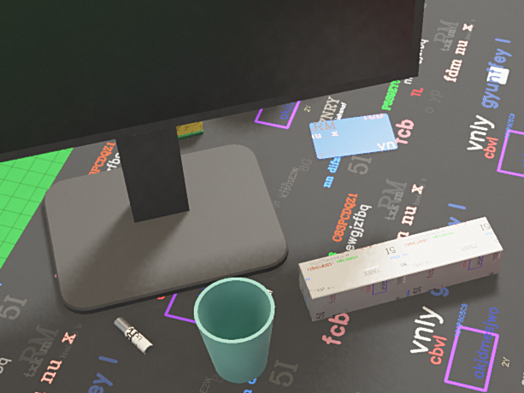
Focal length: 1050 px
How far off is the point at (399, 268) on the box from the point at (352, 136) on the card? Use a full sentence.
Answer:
The Euclidean distance from the point at (352, 136) on the card to the point at (399, 268) on the box measures 21.3 cm.
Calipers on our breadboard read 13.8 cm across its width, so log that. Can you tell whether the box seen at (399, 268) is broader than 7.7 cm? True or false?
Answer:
False.
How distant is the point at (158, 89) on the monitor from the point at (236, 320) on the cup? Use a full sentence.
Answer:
Measured in 3D, the distance from the point at (236, 320) on the cup to the point at (158, 89) on the monitor is 21.4 cm.
